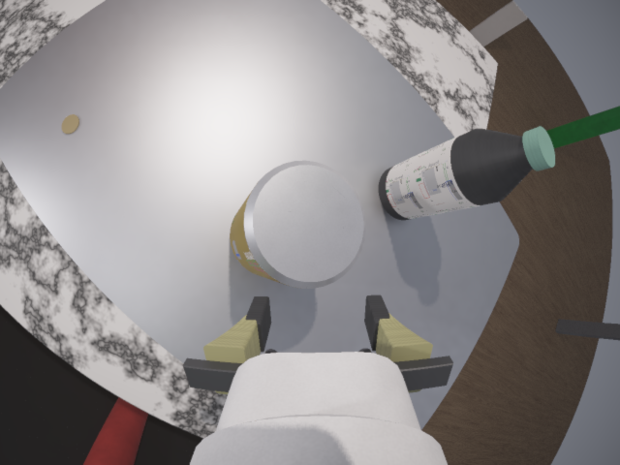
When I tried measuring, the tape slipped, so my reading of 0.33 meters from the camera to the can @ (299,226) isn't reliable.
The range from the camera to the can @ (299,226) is 0.158 meters.
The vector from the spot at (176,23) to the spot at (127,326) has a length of 0.319 meters.
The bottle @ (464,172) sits 0.196 meters from the camera.
